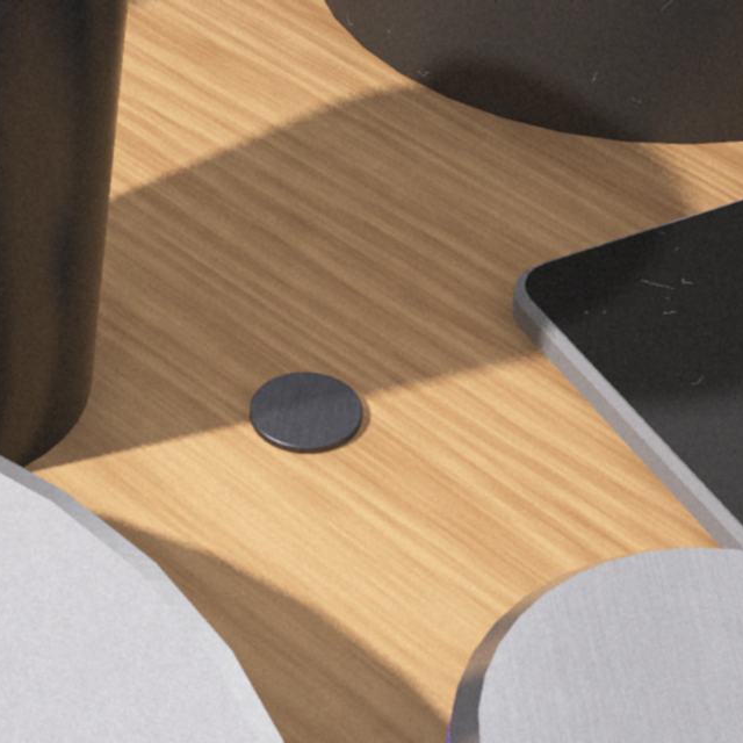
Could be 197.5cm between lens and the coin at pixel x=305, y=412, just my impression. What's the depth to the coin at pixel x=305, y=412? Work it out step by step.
True size ≈ 2.1 cm
Edges: (250, 412), (361, 412)
Size in the image = 361 − 250 = 111 px
Focal length ≈ 2120 px
Distance from the camera = focal length × true size ÷ size in the image = 2120 × 2.1 ÷ 111 = 40.1 cm
